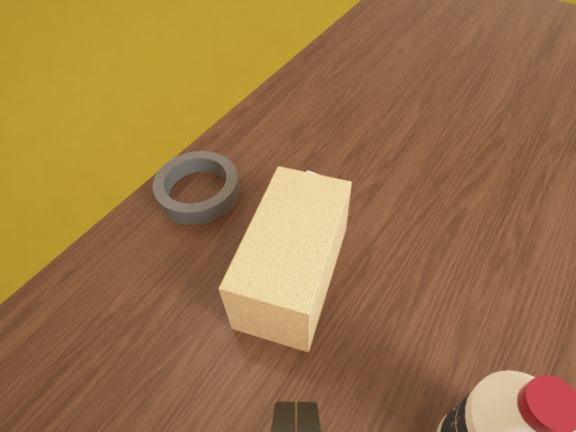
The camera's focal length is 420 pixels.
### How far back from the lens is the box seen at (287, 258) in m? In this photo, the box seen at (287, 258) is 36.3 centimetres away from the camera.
0.363 m

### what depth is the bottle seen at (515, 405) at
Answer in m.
~0.246 m

